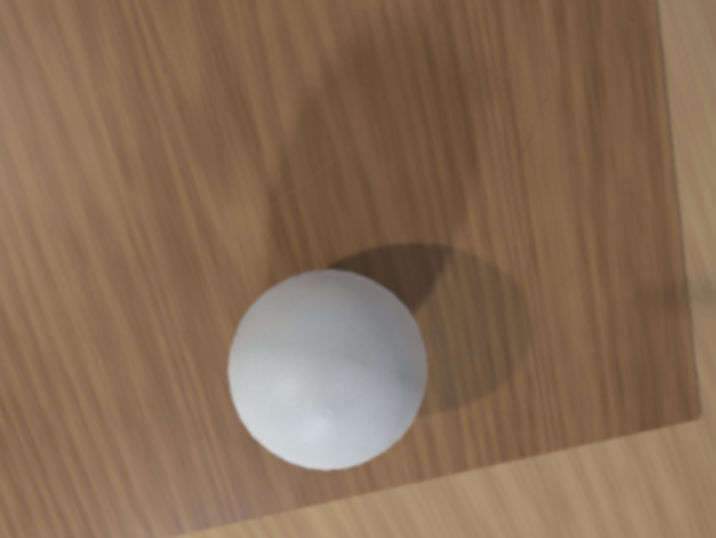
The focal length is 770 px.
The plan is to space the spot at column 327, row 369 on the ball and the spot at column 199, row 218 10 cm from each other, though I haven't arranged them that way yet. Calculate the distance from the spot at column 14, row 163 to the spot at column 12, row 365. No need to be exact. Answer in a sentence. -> Taking depth into account, the spot at column 14, row 163 and the spot at column 12, row 365 are 7 cm apart.
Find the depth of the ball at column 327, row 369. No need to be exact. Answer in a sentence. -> The ball at column 327, row 369 sits 19 cm from the camera.
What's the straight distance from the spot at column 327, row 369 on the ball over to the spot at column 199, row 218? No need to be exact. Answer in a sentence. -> The distance from the spot at column 327, row 369 on the ball to the spot at column 199, row 218 is 7 cm.
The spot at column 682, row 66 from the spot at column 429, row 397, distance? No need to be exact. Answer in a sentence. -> As the crow flies, the spot at column 682, row 66 to the spot at column 429, row 397 is 13 cm.
